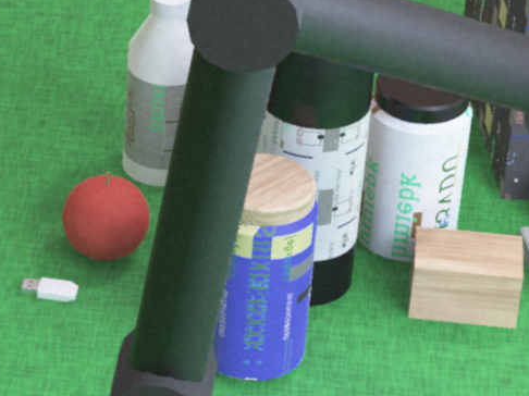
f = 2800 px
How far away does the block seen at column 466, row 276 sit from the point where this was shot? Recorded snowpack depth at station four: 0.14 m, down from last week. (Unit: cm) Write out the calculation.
Real size ~ 7.7 cm
Edge pixels: (410, 271), (522, 282)
Apparent size = sqrt((522 - 410)**2 + (282 - 271)**2) = 113 px
Depth = focal length * real size / apparent size = 2800 * 7.7 / 113 = 190.8 cm
